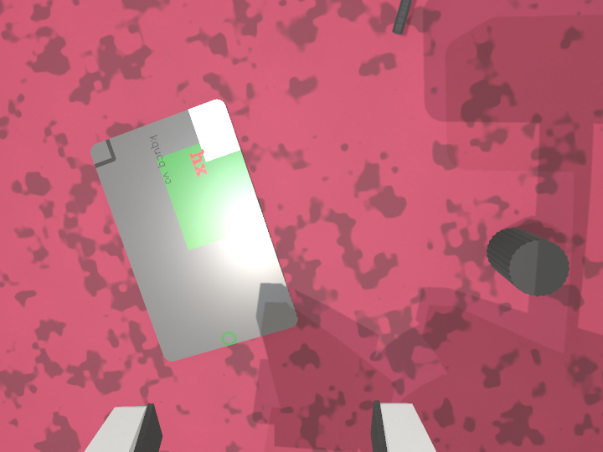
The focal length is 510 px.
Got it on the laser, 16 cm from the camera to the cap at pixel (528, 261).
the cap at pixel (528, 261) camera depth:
16 cm
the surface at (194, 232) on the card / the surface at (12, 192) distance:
8.1 cm
